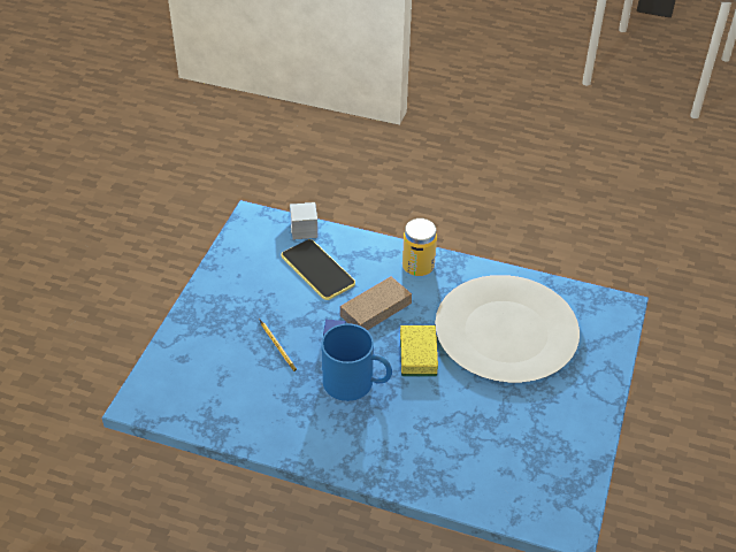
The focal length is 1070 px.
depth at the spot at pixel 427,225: 2.04 metres
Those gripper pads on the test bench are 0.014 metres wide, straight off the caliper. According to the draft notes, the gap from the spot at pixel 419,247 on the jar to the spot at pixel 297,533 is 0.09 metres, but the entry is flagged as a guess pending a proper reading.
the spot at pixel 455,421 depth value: 1.84 metres
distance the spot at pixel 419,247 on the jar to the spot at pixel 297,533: 0.79 metres
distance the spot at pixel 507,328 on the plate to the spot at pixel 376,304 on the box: 0.25 metres
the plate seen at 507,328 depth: 1.99 metres
